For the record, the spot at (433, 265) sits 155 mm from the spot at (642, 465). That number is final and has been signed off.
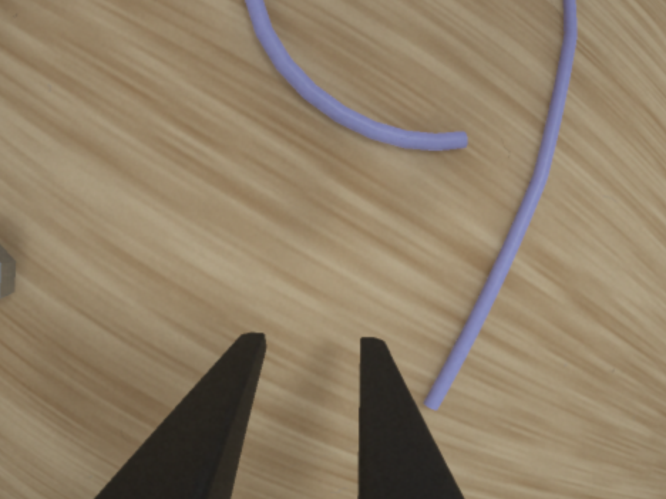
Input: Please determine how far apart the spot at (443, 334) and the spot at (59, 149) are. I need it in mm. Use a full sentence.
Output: Measured point to point, the spot at (443, 334) and the spot at (59, 149) are 124 mm apart.
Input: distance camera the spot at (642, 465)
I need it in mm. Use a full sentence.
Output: The camera sees the spot at (642, 465) at a depth of 143 mm.
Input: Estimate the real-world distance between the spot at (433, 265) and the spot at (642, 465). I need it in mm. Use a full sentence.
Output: The spot at (433, 265) and the spot at (642, 465) are 155 mm apart.
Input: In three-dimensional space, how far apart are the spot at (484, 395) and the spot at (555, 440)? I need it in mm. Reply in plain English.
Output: Straight-line distance, the spot at (484, 395) to the spot at (555, 440): 42 mm.
